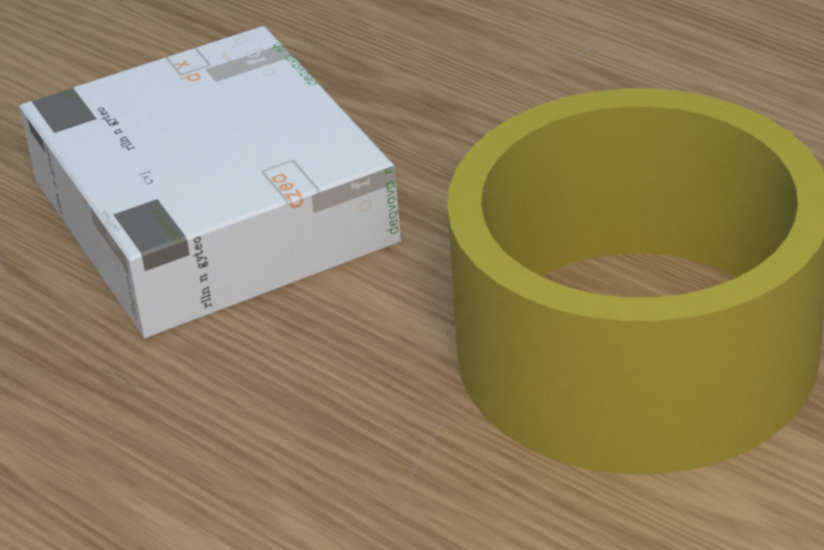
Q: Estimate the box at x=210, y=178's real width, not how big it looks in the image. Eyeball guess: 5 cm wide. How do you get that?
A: Distance from the camera ≈ 55.9 cm
Opposite edges: (67, 227), (351, 119)
Size in the image = √((351 − 67)² + (227 − 119)²) = 304 px
Focal length ≈ 2050 px
Actual size = distance from the camera × size in the image ÷ focal length = 55.9 × 304 ÷ 2050 = 8.3 cm
